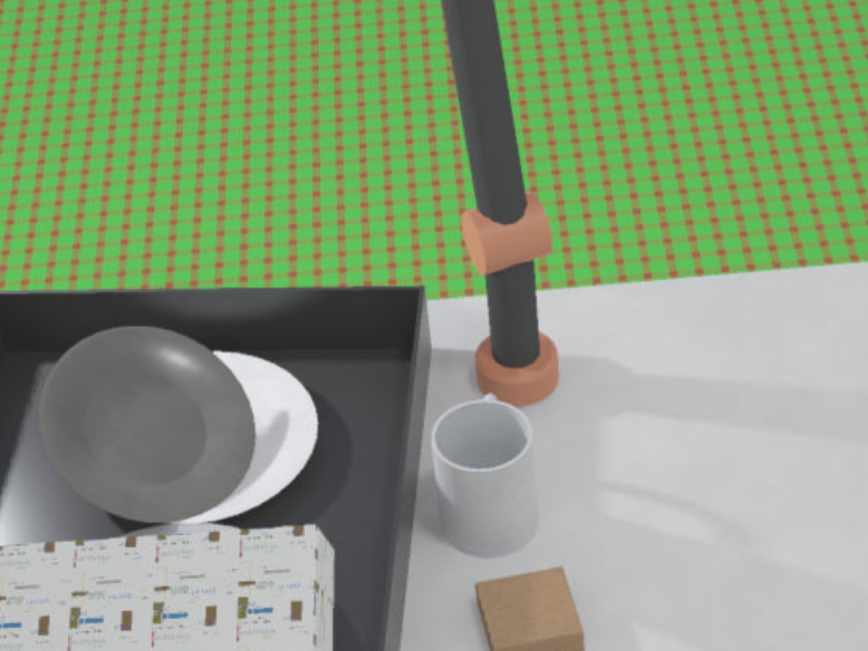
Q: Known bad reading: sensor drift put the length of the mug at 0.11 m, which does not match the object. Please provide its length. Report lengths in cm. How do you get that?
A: Depth ≈ 191.0 cm
Edge pixels: (477, 400), (495, 557)
Size in the image = √((495 - 477)² + (557 - 400)²) = 158 px
Focal length ≈ 2340 px
True size = depth · size in the image / focal length = 191.0 · 158 / 2340 = 12.9 cm
